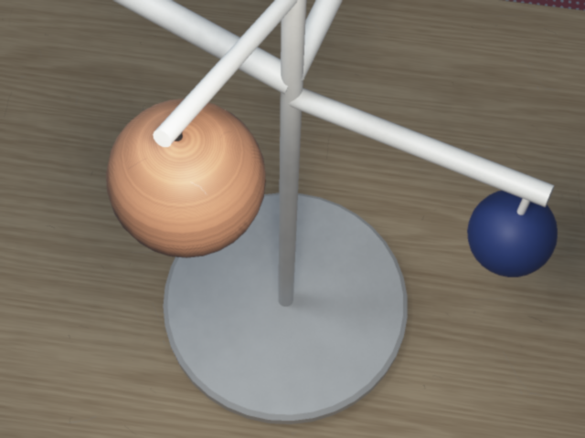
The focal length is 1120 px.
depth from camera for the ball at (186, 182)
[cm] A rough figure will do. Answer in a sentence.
The ball at (186, 182) sits 37 cm from the camera.

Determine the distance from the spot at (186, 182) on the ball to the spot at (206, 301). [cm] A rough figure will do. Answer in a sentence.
The 3D distance between the spot at (186, 182) on the ball and the spot at (206, 301) comes to 35 cm.

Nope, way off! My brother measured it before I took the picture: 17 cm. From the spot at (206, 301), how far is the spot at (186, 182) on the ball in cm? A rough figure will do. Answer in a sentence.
A straight line from the spot at (186, 182) on the ball to the spot at (206, 301) would be 17 cm long.

